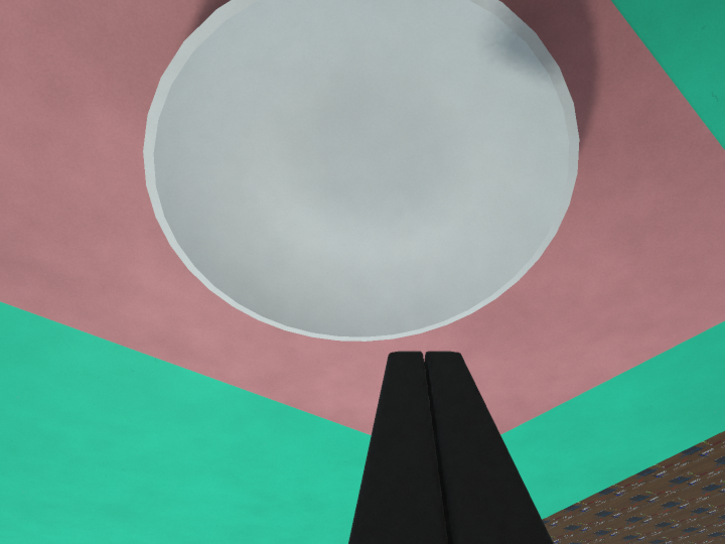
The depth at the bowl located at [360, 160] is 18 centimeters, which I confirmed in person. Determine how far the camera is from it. 18 centimeters
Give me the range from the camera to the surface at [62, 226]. 20.3 centimeters
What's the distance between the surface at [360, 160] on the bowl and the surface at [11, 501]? 48.3 centimeters
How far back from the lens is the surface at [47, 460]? 36.2 centimeters
